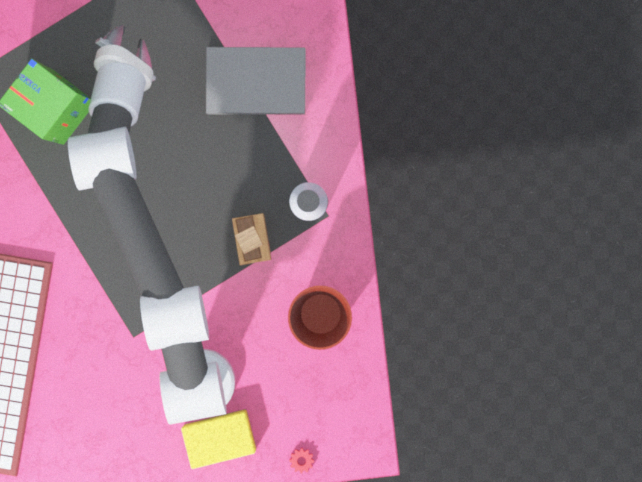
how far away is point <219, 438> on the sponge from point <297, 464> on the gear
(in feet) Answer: roughly 0.4ft
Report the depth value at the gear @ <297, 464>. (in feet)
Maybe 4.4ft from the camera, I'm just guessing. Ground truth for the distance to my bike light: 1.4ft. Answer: roughly 9ft
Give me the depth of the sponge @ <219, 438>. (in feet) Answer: roughly 8.9ft
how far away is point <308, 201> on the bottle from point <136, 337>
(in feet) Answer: roughly 1.1ft
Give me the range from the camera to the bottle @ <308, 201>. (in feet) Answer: roughly 8.5ft
